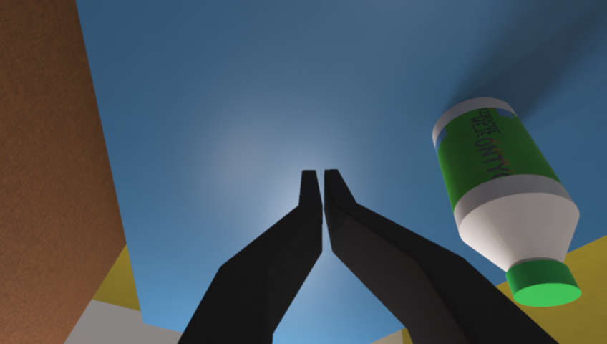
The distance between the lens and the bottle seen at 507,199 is 172 millimeters.
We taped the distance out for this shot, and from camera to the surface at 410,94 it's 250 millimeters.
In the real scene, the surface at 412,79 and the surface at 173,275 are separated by 577 millimeters, point to point.
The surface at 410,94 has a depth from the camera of 250 millimeters.
